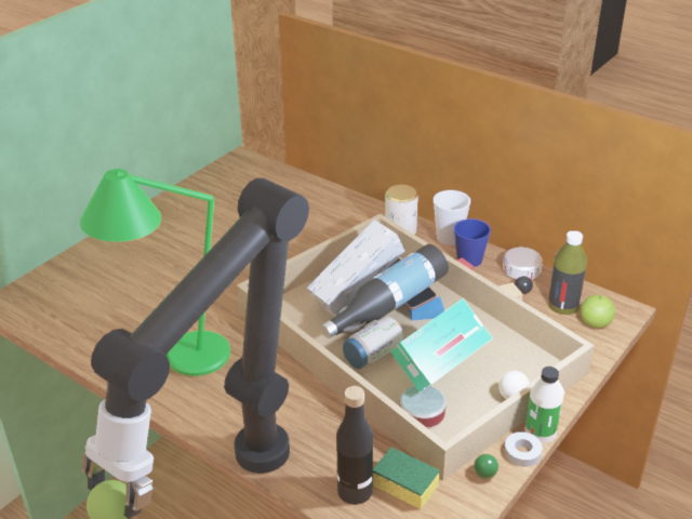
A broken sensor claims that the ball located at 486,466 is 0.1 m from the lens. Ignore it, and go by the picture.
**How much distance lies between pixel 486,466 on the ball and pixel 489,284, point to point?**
0.46 m.

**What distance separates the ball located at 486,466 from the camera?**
1.6 m.

